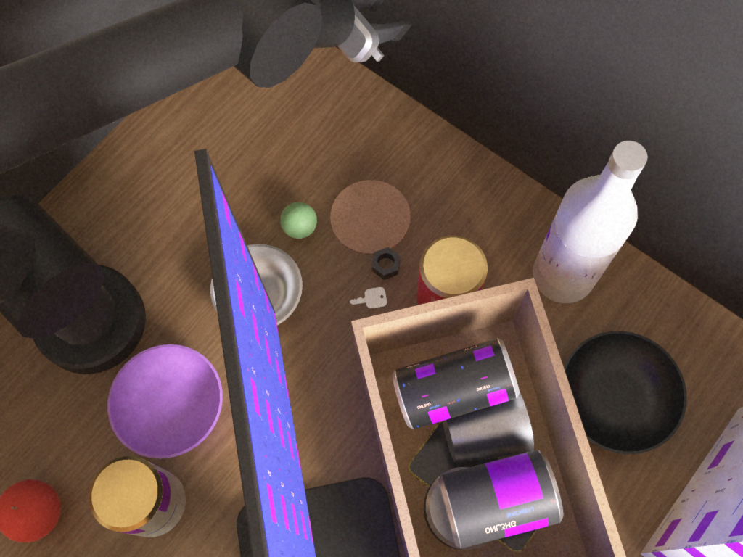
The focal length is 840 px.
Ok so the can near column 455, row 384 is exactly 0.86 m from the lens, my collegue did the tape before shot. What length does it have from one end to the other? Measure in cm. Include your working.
Depth ≈ 86.0 cm, as given
Opposite edges: (398, 401), (512, 366)
Size in the image = √((512 - 398)² + (401 - 366)²) = 119 px
Real size = depth · size in the image / focal length = 86.0 · 119 / 840 = 12.2 cm
